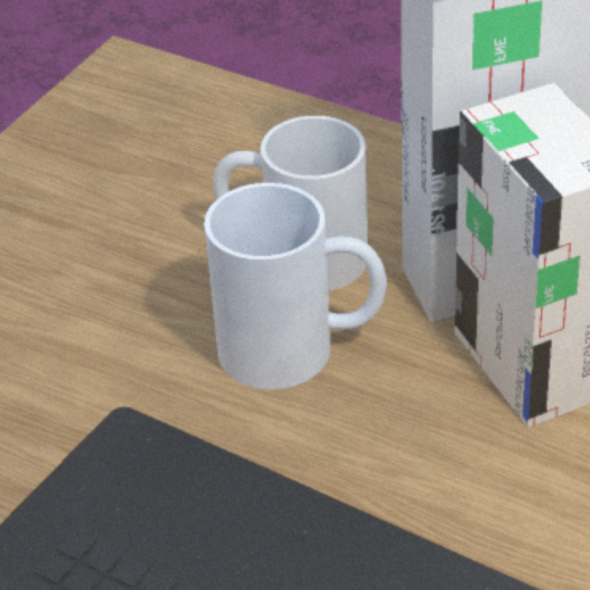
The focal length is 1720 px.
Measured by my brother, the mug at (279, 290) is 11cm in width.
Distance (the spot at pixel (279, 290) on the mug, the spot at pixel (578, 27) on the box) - 24.5cm.
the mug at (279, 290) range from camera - 106.8cm.
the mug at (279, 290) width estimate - 11cm.
